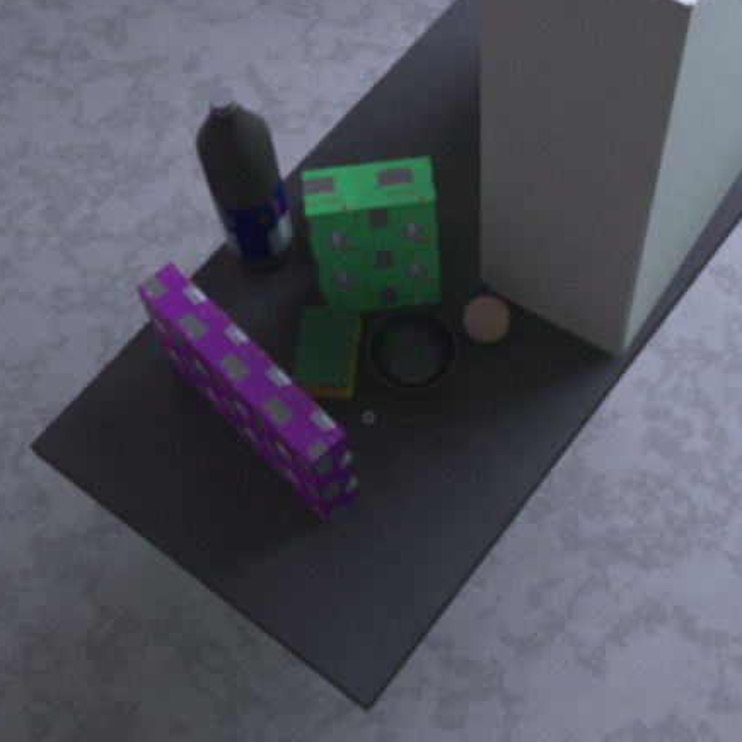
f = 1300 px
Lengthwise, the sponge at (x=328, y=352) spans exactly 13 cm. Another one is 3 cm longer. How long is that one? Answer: 16 cm
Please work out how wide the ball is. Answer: 6 cm
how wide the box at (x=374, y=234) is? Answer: 17 cm
